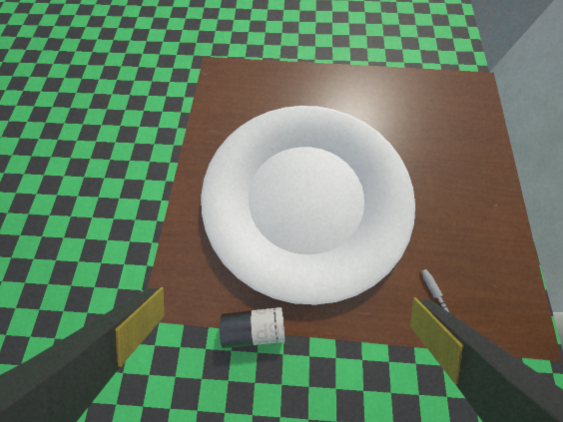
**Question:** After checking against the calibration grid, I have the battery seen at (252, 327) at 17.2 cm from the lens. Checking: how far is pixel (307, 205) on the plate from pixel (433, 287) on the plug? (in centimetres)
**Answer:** 10.8 cm

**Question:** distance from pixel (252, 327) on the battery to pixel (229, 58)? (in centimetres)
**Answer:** 25.3 cm

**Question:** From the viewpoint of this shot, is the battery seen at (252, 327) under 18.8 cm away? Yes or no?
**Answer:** yes

